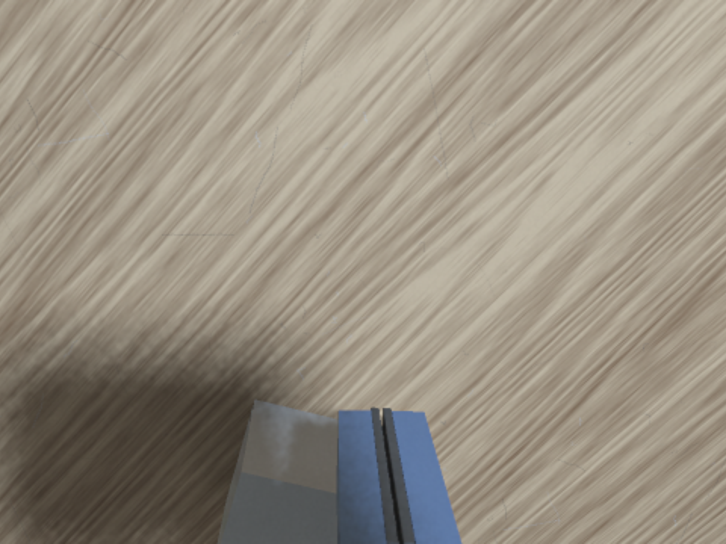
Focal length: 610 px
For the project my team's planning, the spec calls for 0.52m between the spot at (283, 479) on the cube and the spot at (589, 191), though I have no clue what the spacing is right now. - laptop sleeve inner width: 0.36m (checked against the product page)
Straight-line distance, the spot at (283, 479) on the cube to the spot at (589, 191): 0.095m.
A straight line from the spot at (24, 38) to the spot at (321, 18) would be 0.063m long.
